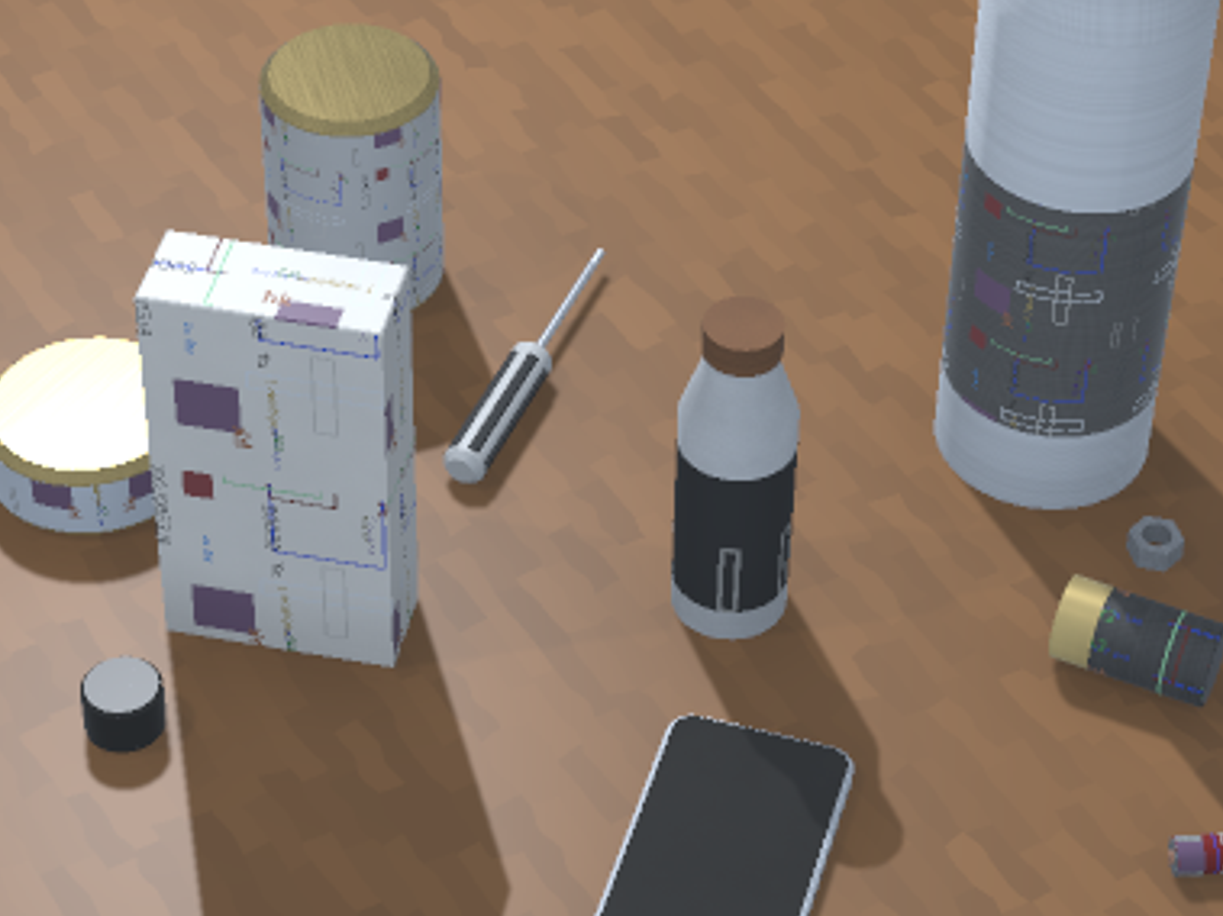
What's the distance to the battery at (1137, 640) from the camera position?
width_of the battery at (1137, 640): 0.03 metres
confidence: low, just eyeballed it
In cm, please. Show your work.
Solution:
True size ≈ 3.0 cm
Edges: (1125, 678), (1150, 602)
Apparent size = sqrt((1150 - 1125)^2 + (678 - 602)^2) = 80 px
Focal length ≈ 3410 px
Depth = focal length * true size / apparent size = 3410 * 3.0 / 80 = 127.9 cm
